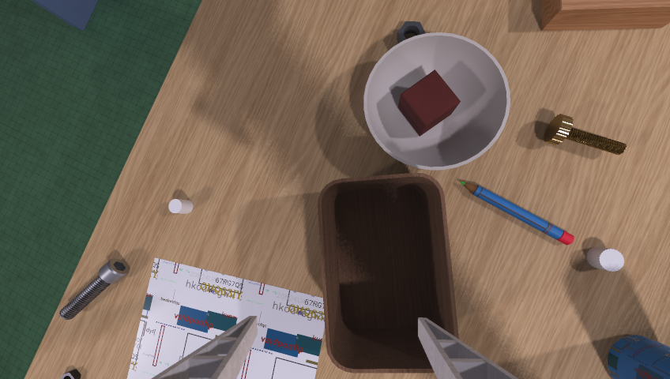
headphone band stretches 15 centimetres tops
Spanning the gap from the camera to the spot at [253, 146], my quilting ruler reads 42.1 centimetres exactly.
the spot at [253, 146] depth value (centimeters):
42.1
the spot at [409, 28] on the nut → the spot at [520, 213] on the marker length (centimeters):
27.1
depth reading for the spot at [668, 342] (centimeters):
33.8
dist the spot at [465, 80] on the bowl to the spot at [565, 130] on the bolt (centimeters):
12.3
